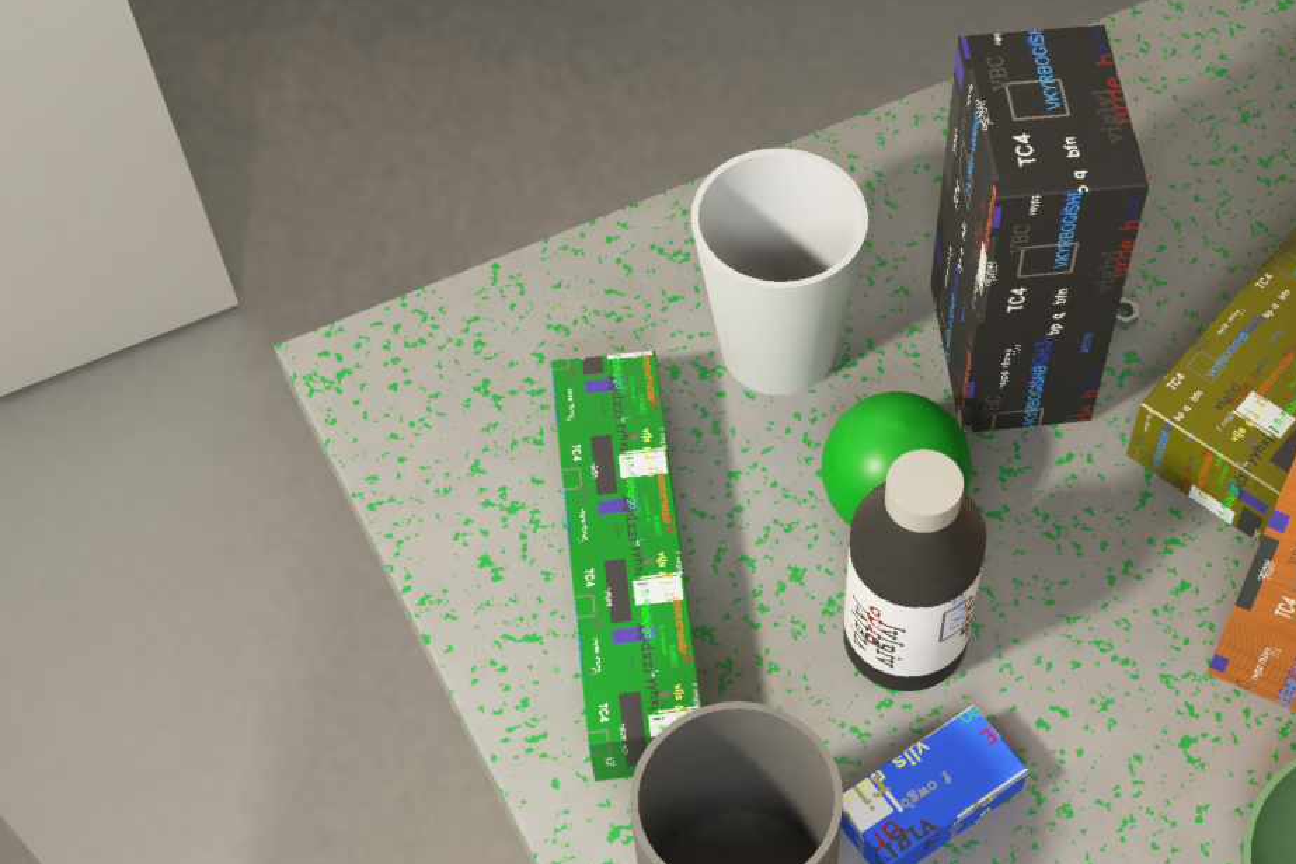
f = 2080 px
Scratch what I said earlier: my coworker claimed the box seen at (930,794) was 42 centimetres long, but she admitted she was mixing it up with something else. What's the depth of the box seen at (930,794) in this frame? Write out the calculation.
Real size ≈ 7.6 cm
Endpoints: (854, 845), (1003, 742)
Size in the image = √((1003 - 854)² + (845 - 742)²) = 181 px
Distance = focal length × real size / size in the image = 2080 × 7.6 / 181 = 87.3 cm
